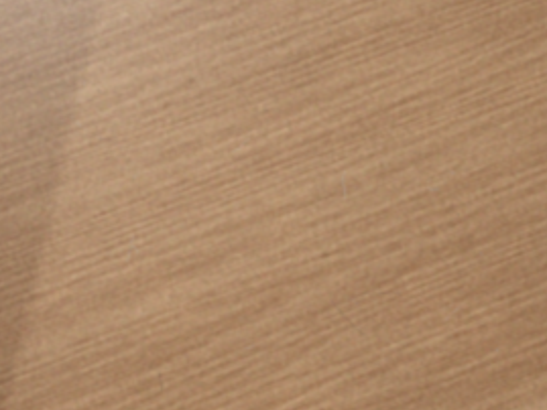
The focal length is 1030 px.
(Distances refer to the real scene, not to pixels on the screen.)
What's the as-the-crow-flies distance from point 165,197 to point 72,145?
I'd say 1.4 inches.
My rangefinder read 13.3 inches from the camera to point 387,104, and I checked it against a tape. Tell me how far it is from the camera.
13.3 inches, going by the figure you gave.
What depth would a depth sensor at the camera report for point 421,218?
It's 13 inches away.
